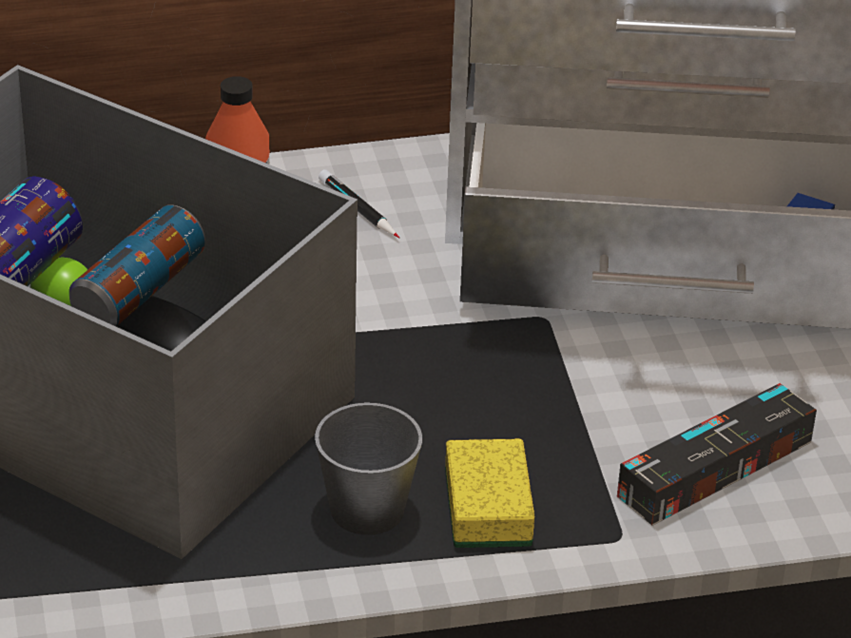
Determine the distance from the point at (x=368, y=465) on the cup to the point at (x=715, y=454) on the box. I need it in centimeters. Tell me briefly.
Close to 30 cm.
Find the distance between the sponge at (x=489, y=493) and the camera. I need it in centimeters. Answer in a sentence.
I'd say 205 cm.
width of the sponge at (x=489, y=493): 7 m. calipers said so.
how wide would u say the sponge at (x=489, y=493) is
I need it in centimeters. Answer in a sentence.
That 7 m doesn't fit this picture. I'd estimate 7 cm.
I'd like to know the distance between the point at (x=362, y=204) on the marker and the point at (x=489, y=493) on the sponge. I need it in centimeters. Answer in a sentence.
It's about 46 cm.
